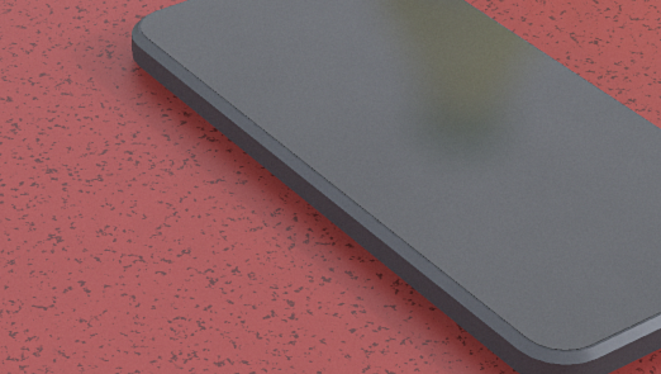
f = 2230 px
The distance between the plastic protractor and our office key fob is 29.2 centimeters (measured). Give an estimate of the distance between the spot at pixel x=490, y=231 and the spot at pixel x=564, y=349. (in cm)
3.7 centimeters
